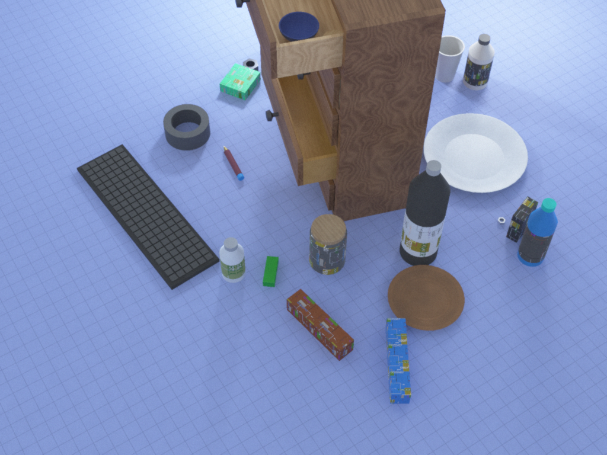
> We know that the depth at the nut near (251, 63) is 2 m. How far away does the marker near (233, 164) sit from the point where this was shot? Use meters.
1.83 m
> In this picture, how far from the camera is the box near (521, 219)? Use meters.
1.69 m
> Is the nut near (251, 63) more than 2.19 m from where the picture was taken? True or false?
False
